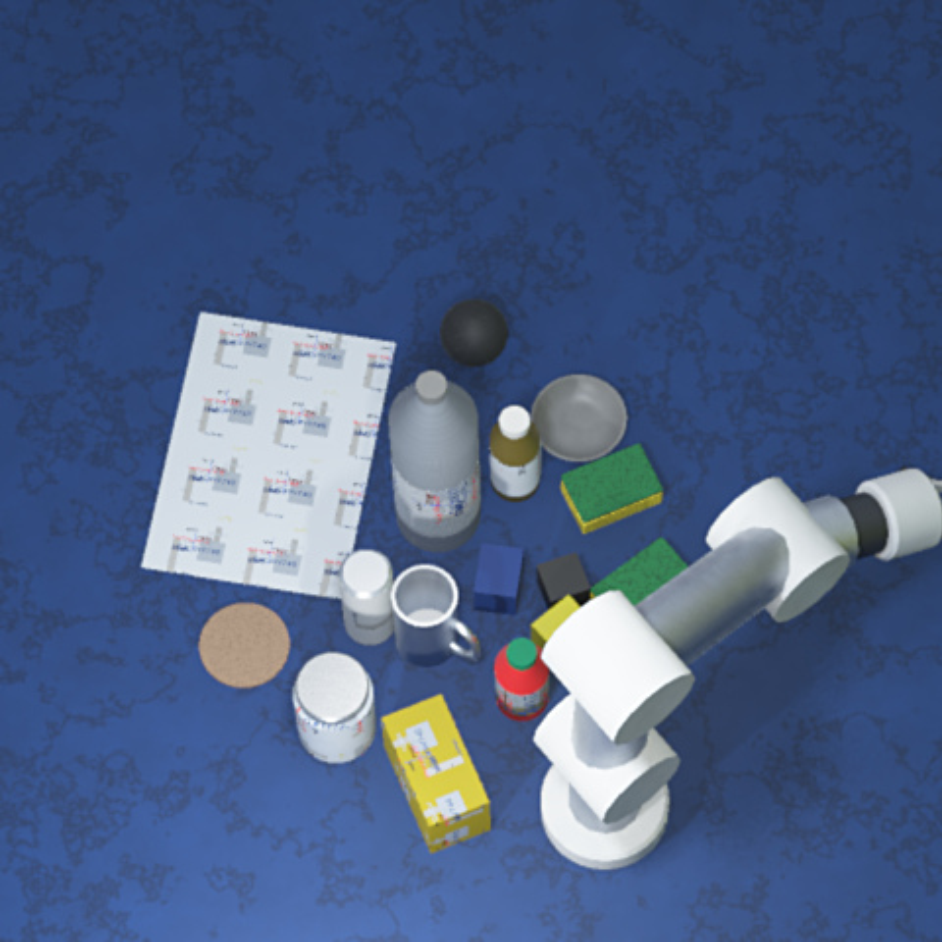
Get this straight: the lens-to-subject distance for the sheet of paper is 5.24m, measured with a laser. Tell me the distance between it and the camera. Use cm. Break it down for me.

Distance ≈ 524.0 cm (your figure)
Answer: 524.0 cm
